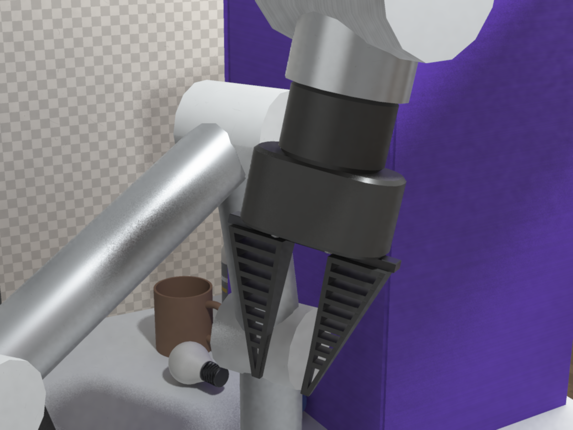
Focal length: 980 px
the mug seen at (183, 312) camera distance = 126 centimetres
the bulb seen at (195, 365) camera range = 118.5 centimetres
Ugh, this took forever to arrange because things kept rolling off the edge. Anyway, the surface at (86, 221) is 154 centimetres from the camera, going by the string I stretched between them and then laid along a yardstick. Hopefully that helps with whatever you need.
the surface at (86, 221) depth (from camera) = 154 centimetres
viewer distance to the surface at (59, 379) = 115.2 centimetres
